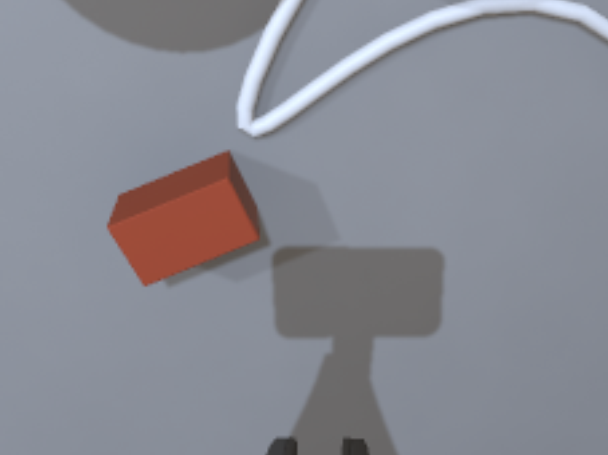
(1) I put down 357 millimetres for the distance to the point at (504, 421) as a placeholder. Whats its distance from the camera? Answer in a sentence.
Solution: The camera is separated from the point at (504, 421) by 315 millimetres.
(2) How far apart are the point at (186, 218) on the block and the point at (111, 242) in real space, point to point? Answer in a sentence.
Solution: From the point at (186, 218) on the block to the point at (111, 242) it is 46 millimetres.
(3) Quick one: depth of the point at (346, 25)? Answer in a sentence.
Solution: The depth of the point at (346, 25) is 238 millimetres.
